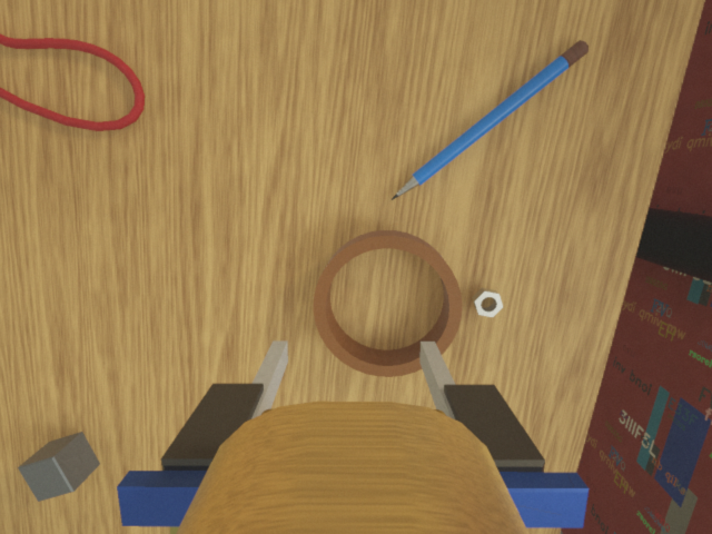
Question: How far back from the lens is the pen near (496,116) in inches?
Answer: Around 9.3 in.

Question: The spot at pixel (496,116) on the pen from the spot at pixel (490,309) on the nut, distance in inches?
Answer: Around 4.7 in.

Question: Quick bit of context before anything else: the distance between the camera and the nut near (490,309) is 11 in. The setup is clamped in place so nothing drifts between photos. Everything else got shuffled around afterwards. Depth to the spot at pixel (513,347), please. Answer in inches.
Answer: Around 11.4 in.

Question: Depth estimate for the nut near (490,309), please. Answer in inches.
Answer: 11 in.

